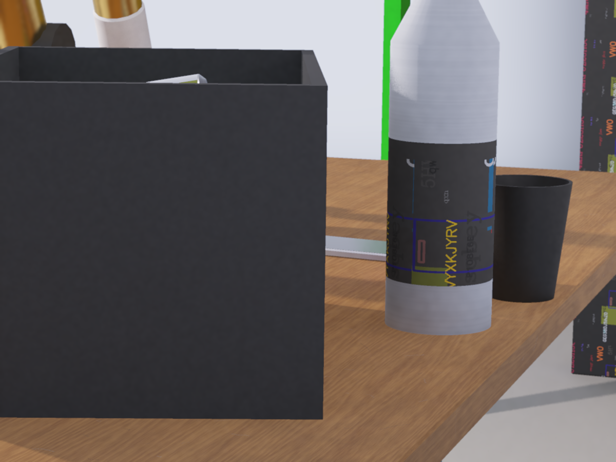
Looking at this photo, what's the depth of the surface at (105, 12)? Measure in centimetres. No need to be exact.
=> approx. 194 cm
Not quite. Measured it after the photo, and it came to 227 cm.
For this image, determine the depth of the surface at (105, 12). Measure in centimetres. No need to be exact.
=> 227 cm
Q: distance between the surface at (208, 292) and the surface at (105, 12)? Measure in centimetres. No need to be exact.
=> approx. 104 cm
